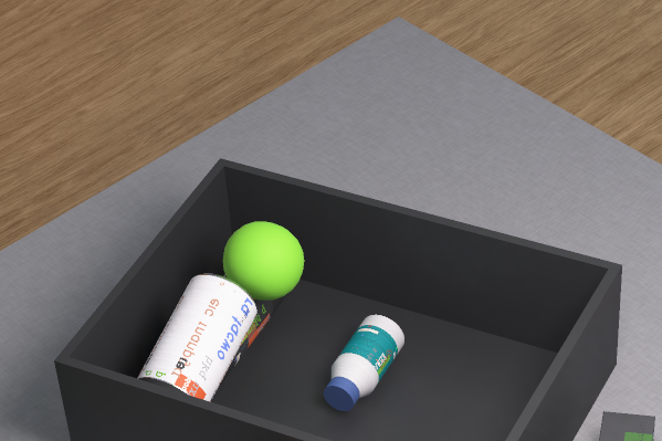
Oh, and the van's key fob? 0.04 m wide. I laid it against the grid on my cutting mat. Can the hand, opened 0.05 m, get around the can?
Nope.

